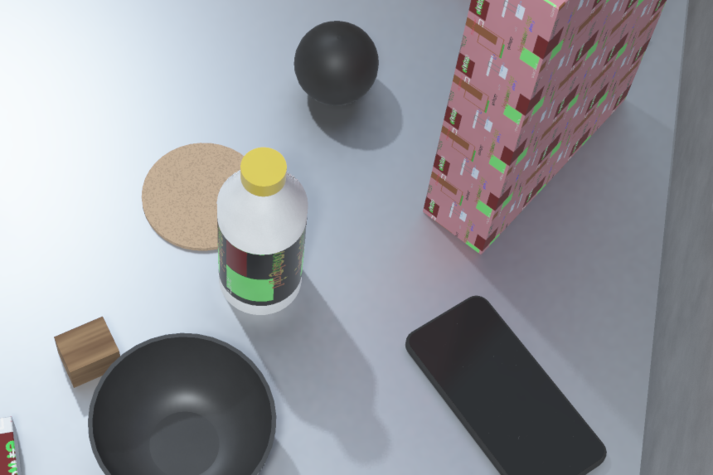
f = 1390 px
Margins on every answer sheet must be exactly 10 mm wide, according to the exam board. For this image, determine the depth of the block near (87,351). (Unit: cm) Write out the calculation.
True size ≈ 3.8 cm
Endpoints: (63, 362), (114, 340)
Size in the image = √((114 - 63)² + (362 - 340)²) = 56 px
Depth = focal length × true size / size in the image = 1390 × 3.8 / 56 = 94.3 cm
